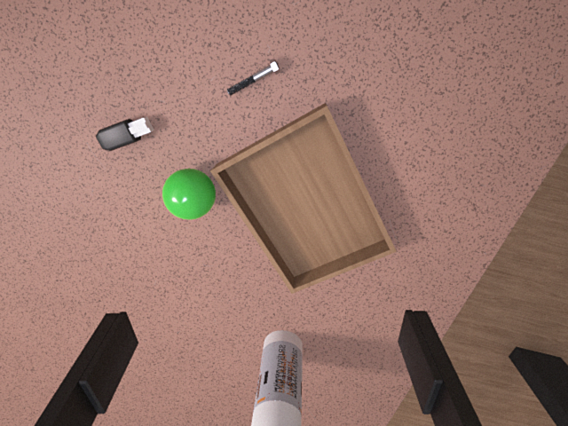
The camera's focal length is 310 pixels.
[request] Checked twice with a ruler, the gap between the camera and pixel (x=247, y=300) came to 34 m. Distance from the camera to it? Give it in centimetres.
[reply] That 34 m doesn't fit this picture. I'd estimate 33.5 centimeters.
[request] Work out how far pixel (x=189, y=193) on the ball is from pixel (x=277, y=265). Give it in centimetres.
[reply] Approx. 10.2 centimeters.
